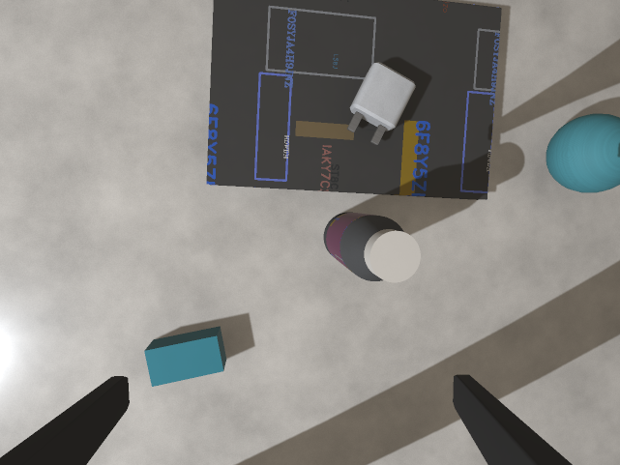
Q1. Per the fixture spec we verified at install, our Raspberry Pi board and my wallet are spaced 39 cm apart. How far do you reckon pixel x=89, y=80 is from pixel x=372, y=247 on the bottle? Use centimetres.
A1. About 26.8 centimeters.

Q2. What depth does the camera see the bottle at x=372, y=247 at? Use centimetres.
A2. About 22.1 centimeters.

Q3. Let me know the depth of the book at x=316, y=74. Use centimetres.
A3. About 31.9 centimeters.

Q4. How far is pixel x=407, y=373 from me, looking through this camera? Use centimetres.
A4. About 36.5 centimeters.

